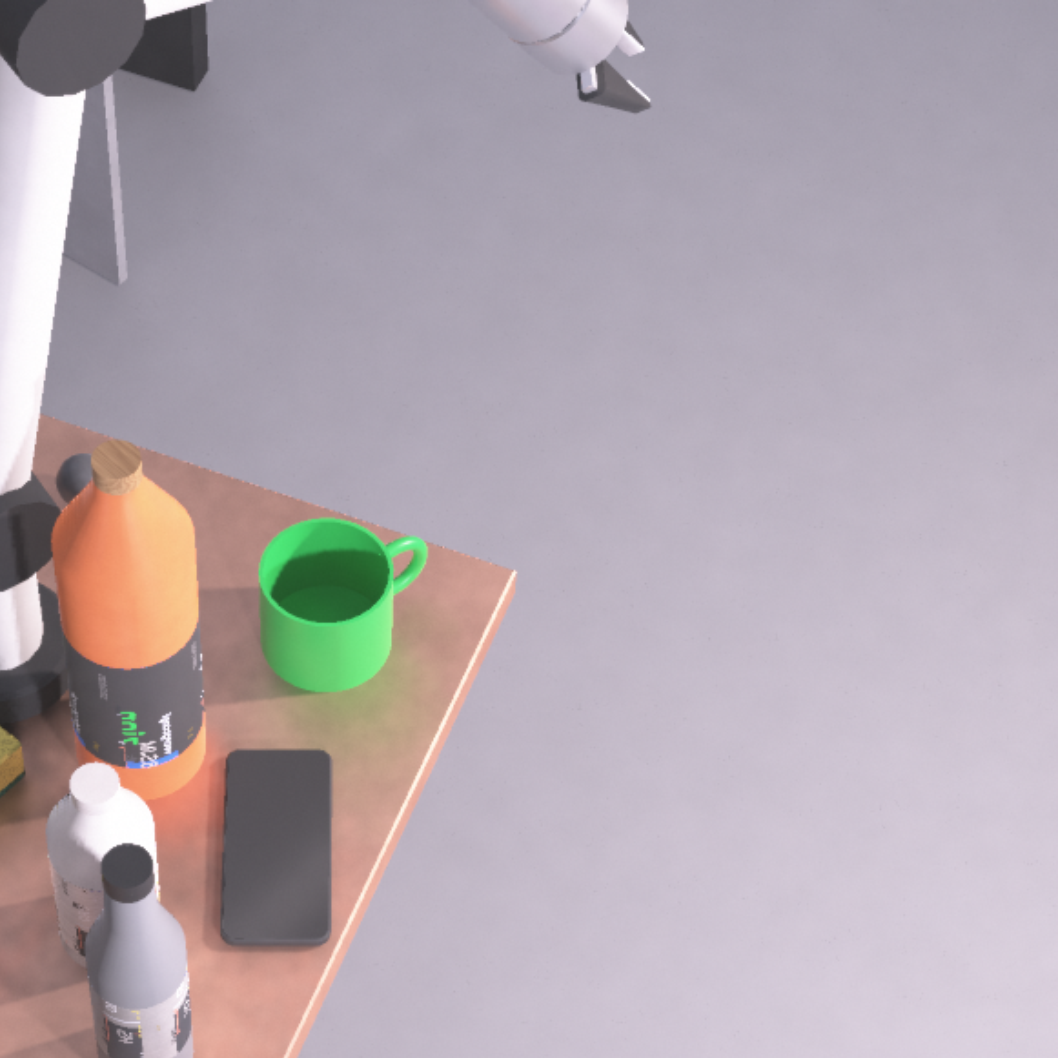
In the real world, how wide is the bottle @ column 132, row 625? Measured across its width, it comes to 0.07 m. 0.07 m
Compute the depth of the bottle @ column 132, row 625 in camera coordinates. 1.55 m
